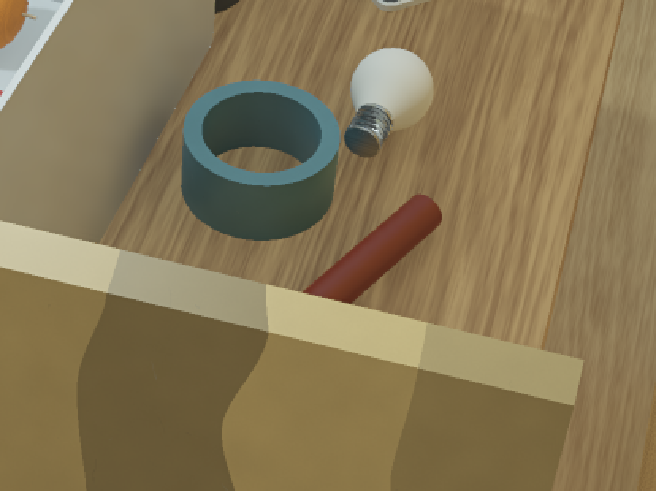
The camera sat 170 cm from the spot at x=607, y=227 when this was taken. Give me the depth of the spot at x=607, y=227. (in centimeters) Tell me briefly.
Depth: 170 cm.
